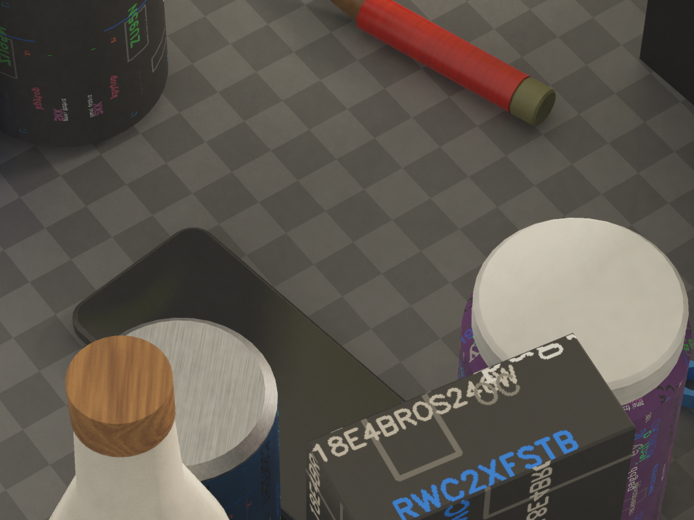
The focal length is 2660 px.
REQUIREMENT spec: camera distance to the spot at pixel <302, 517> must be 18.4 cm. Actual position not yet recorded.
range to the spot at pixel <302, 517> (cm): 97.8
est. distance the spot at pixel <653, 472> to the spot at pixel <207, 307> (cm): 20.4
